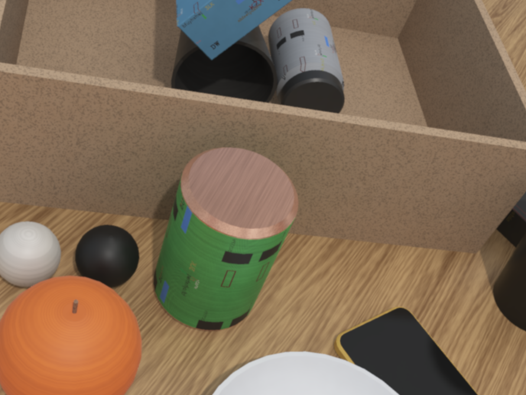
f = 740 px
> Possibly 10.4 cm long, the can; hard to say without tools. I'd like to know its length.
around 12.5 cm
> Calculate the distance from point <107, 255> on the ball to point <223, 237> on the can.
around 9.2 cm
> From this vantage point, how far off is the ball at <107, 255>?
around 47.9 cm
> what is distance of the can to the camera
around 43 cm
